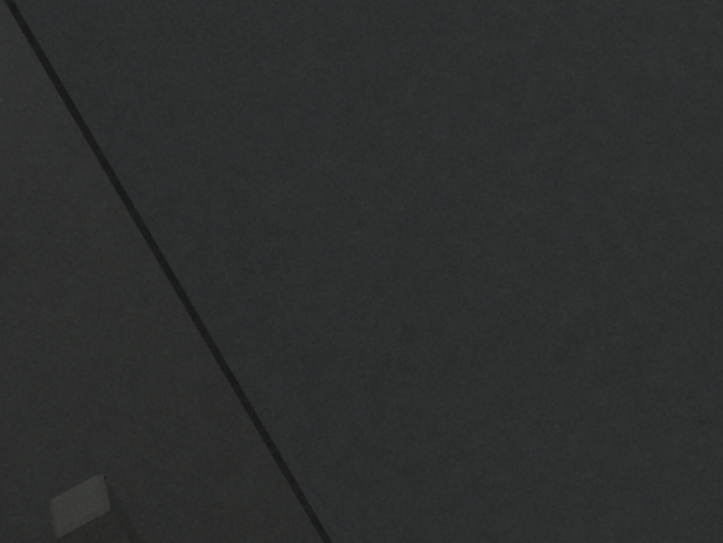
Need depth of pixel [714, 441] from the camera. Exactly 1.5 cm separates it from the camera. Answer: It looks closer to 1.5 m, so I'd double-check that 1.5 cm.
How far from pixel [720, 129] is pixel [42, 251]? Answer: 3 m
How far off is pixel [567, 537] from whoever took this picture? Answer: 1.5 m
